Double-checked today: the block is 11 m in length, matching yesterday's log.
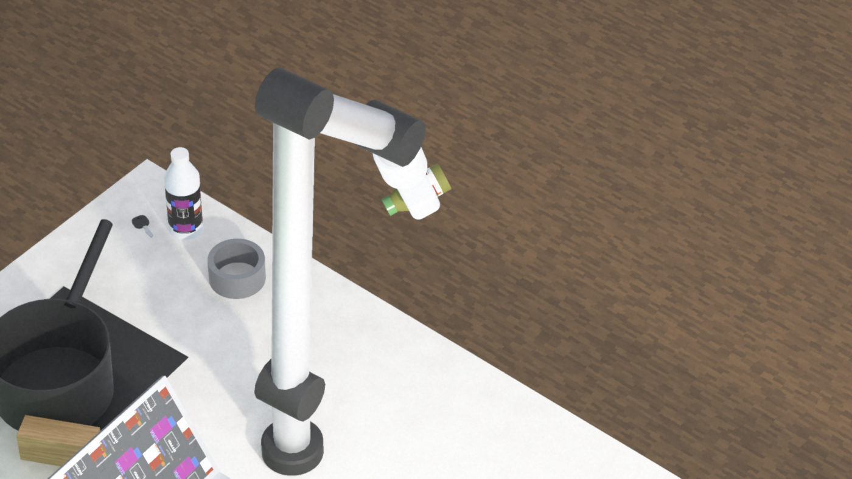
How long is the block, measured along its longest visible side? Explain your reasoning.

11 m can't be right, so I'll go by the picture.
Distance ≈ 369.6 cm
Endpoints: (16, 436), (82, 447)
Span in pixels = √((82 − 16)² + (447 − 436)²) = 67 px
Focal length ≈ 2360 px
Physical span = distance × span in pixels ÷ focal length = 369.6 × 67 ÷ 2360 = 10.5 cm
